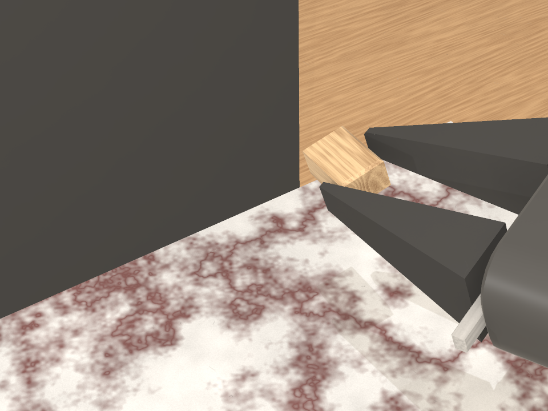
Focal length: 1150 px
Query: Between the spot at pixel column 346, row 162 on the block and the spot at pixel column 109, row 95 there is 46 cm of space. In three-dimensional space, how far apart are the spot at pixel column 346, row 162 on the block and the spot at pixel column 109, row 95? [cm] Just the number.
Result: 46
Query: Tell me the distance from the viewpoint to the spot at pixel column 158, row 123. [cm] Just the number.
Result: 89.8
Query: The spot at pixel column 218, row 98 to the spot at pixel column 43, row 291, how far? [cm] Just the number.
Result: 20.9
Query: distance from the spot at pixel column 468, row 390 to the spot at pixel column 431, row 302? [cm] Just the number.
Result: 6.6
